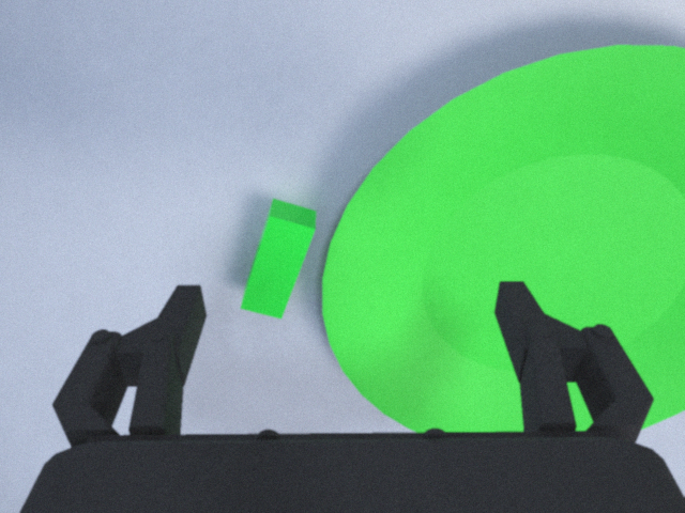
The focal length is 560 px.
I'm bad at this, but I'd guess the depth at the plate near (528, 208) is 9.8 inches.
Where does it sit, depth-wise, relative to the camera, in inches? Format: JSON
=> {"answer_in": 9.3}
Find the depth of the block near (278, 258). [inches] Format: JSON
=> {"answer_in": 9.3}
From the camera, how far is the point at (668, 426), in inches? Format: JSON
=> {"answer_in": 12.8}
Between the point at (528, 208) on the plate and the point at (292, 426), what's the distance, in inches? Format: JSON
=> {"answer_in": 7}
